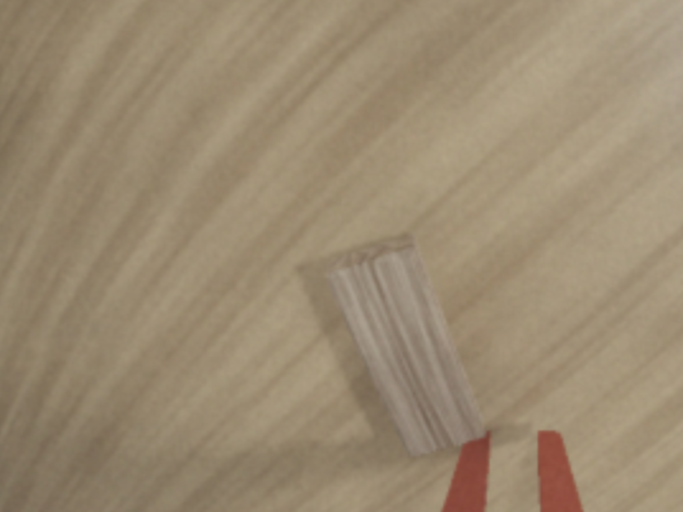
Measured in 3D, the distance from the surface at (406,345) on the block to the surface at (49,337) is 0.109 meters.
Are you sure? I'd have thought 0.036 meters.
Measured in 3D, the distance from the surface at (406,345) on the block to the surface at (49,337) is 0.109 meters.
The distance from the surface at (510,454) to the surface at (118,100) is 0.139 meters.
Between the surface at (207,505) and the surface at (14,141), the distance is 0.121 meters.
